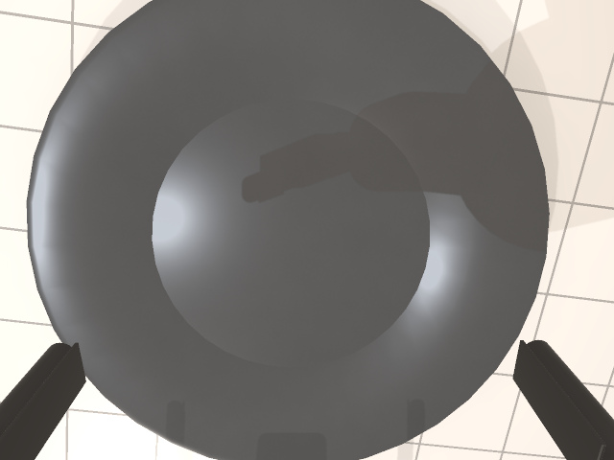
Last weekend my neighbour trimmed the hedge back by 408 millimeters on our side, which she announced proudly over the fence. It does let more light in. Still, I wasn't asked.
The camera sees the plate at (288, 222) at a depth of 200 millimeters.
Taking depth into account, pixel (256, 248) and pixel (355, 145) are 63 millimeters apart.
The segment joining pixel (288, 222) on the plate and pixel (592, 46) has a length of 148 millimeters.
